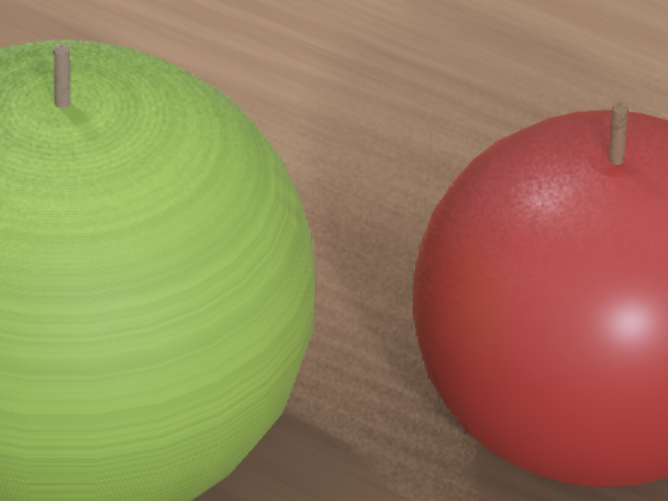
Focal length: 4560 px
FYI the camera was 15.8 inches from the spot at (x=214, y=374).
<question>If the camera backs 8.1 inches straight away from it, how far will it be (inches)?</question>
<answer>23.9 inches.</answer>
